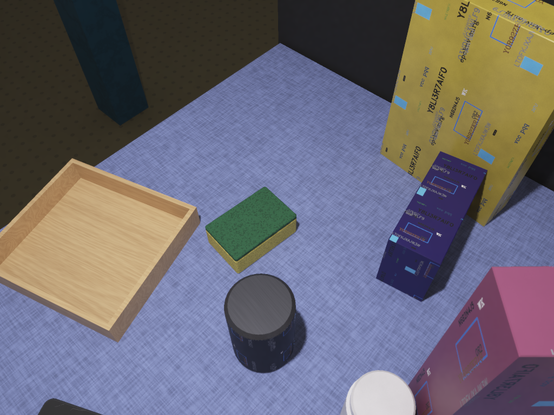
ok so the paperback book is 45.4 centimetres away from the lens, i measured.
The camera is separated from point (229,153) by 76.4 centimetres.
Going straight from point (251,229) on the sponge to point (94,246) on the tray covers 22.1 centimetres.
